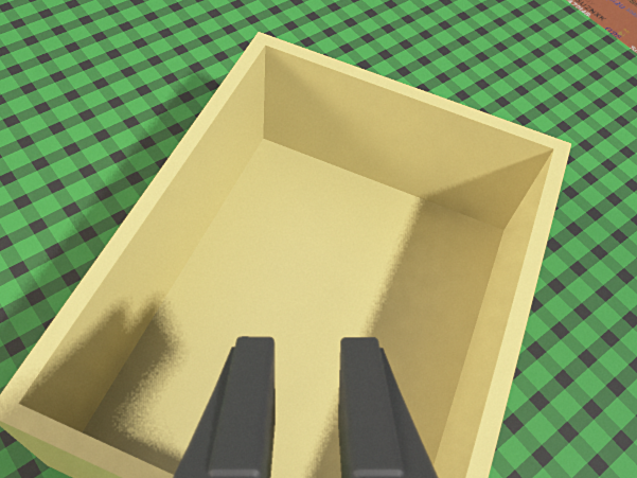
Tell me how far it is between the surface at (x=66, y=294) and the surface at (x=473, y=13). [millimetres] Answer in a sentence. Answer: A string stretched from the surface at (x=66, y=294) to the surface at (x=473, y=13) would measure 224 millimetres.
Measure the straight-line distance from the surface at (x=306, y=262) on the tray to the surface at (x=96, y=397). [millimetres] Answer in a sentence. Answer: The direct distance between the surface at (x=306, y=262) on the tray and the surface at (x=96, y=397) works out to 80 millimetres.
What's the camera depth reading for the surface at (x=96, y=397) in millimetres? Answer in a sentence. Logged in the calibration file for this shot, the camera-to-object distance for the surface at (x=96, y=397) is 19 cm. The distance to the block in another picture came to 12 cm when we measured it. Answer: Measured from the camera, the surface at (x=96, y=397) is 190 millimetres away.
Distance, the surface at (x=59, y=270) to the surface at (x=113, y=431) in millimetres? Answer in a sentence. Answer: The 3D distance between the surface at (x=59, y=270) and the surface at (x=113, y=431) comes to 61 millimetres.
